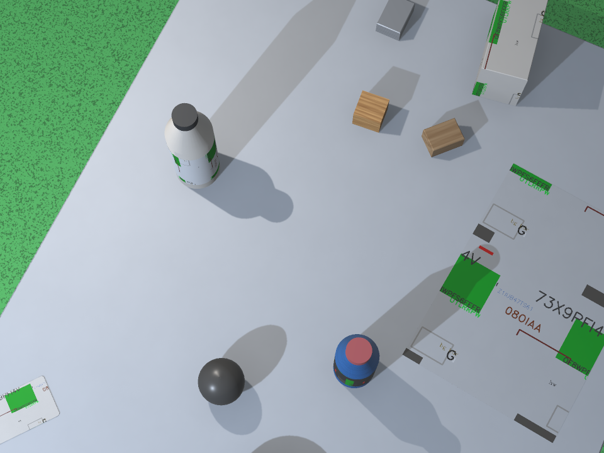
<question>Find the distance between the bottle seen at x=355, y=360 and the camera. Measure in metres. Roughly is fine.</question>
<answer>1.2 metres</answer>
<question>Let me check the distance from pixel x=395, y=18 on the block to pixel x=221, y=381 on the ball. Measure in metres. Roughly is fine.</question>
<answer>0.5 metres</answer>
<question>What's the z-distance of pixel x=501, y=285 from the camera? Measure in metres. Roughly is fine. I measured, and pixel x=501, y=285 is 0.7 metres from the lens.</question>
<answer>0.7 metres</answer>
